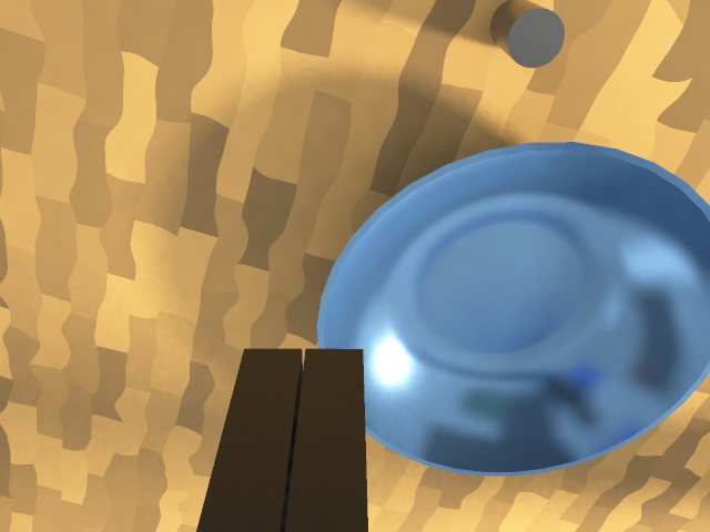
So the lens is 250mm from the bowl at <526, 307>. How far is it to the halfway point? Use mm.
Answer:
Going by the figure you gave, it's 125mm.
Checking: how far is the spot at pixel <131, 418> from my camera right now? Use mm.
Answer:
293mm.
